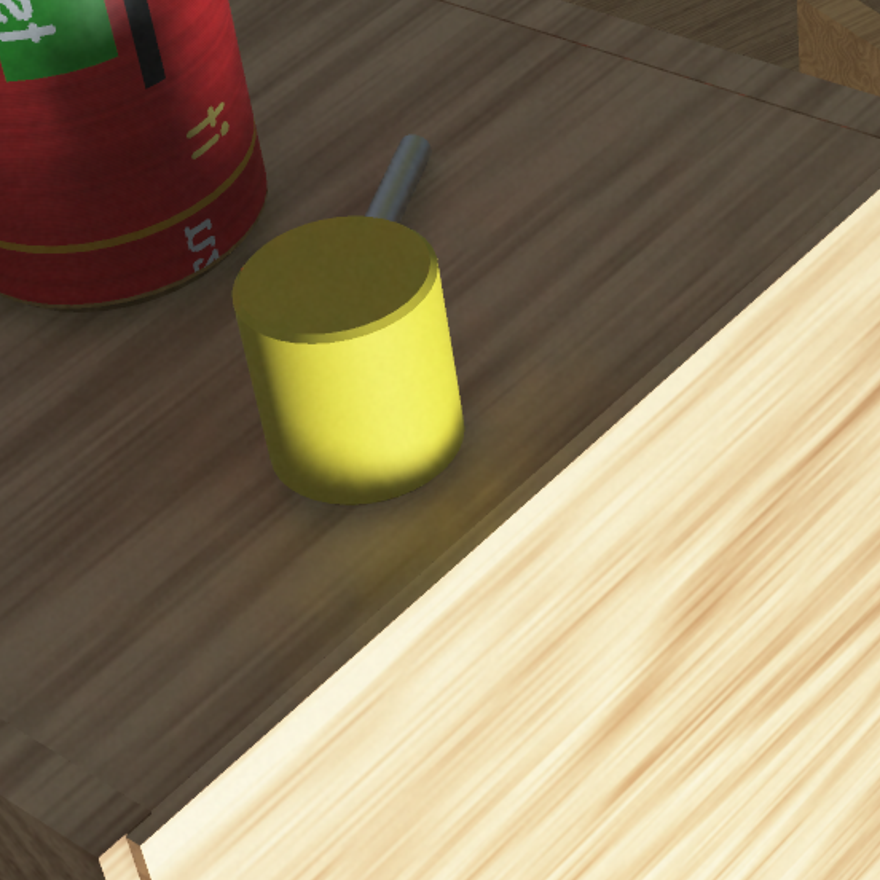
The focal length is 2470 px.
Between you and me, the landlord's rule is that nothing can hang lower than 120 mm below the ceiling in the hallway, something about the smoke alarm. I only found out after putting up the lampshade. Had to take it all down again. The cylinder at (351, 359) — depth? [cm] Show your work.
Actual size ≈ 5.1 cm
Edge pixels: (325, 220), (372, 502)
Size in pixels = √((372 - 325)² + (502 - 220)²) = 286 px
Distance from the camera = focal length · actual size / size in pixels = 2470 · 5.1 / 286 = 44.0 cm
